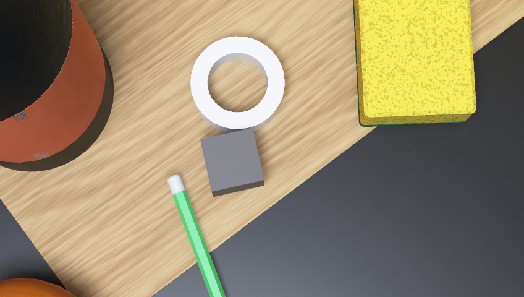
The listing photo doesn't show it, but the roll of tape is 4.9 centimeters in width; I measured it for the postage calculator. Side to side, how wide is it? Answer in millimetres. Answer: 49 mm
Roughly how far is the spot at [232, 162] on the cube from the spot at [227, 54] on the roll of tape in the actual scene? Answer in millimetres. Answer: Straight line: 59 mm.
